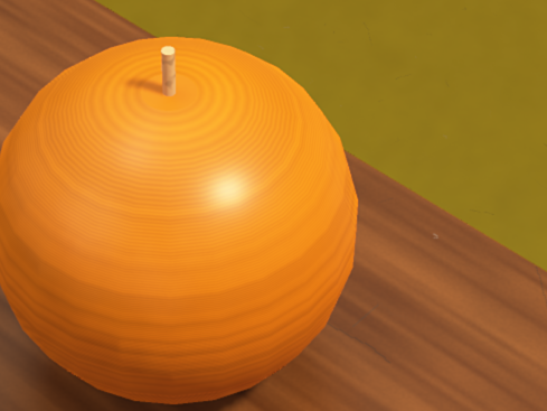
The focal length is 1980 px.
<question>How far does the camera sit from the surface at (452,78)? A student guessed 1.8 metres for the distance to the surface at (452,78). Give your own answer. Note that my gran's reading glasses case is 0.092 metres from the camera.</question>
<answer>1.72 metres</answer>
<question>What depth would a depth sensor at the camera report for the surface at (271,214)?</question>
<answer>0.36 metres</answer>
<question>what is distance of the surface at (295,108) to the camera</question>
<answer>0.38 metres</answer>
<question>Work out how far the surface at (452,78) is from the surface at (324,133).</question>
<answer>1.35 metres</answer>
